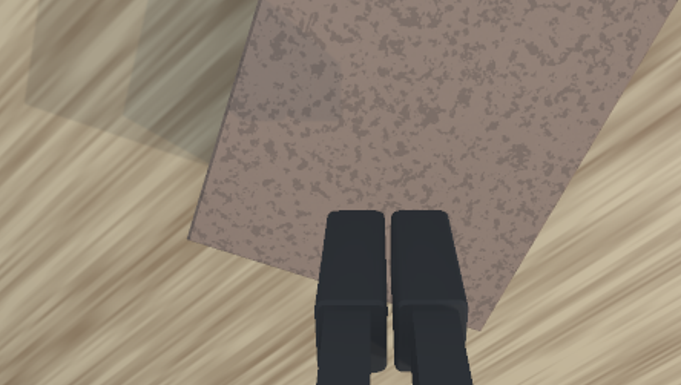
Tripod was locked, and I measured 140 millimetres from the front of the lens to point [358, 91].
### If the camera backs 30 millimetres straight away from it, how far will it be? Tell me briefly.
That would be 170 millimetres.

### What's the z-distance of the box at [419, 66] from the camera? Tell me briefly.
The depth of the box at [419, 66] is 136 millimetres.

